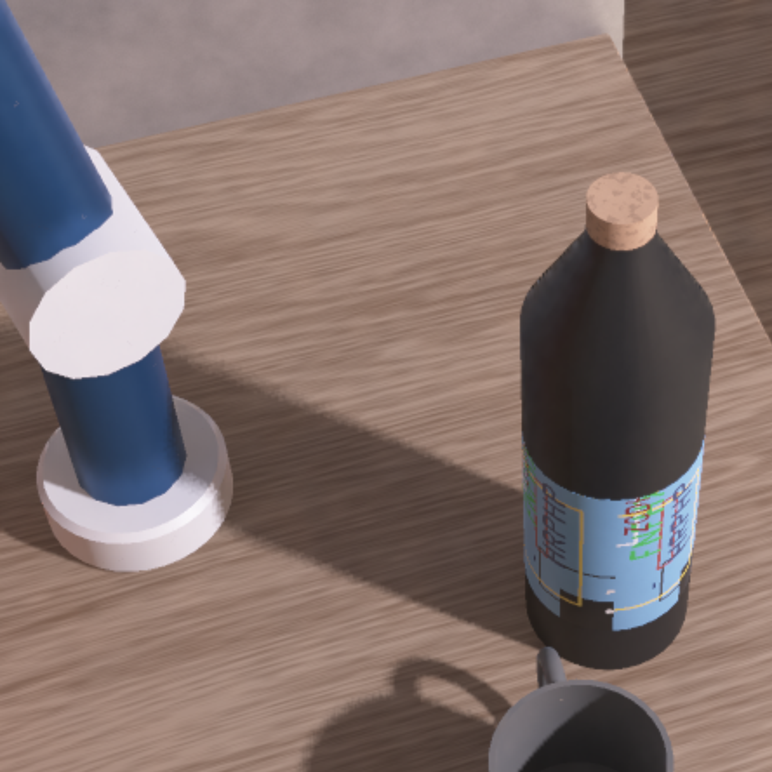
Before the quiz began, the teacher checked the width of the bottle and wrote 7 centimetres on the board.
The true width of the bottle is 7 centimetres.
